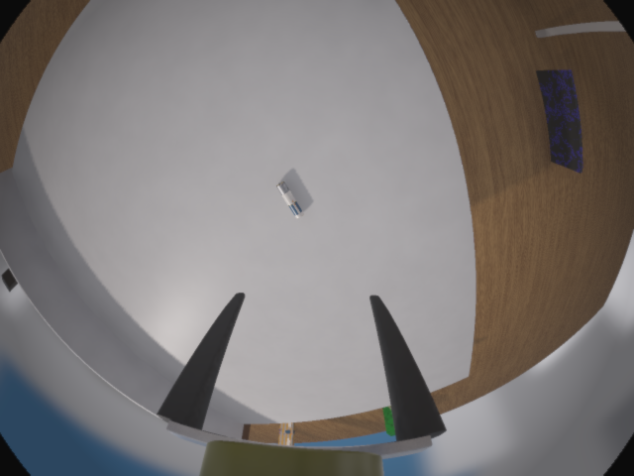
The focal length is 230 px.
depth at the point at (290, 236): 0.283 meters
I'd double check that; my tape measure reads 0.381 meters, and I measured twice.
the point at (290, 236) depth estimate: 0.381 meters
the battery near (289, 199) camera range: 0.336 meters
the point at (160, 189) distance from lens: 0.337 meters
